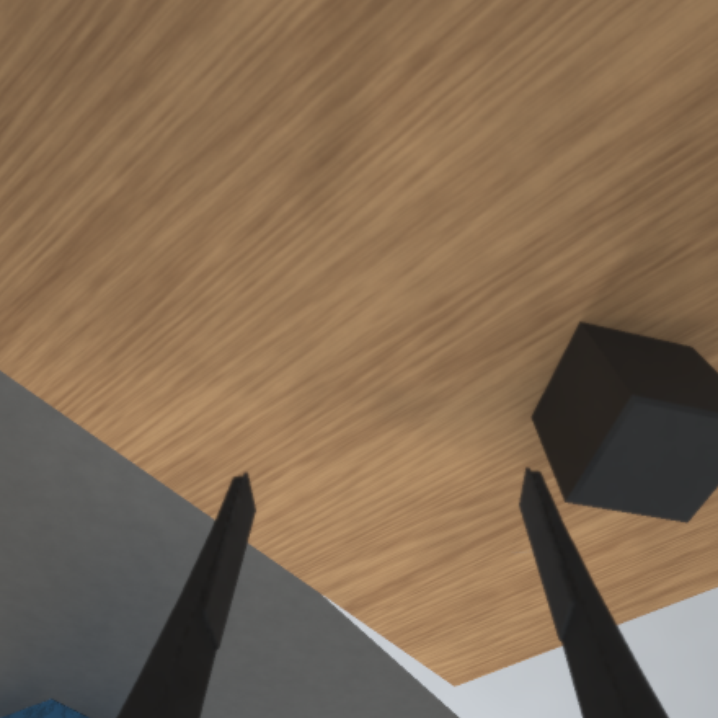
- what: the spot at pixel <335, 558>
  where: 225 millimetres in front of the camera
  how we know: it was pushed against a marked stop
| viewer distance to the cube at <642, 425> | 125 millimetres. |
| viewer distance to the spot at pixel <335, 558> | 225 millimetres. |
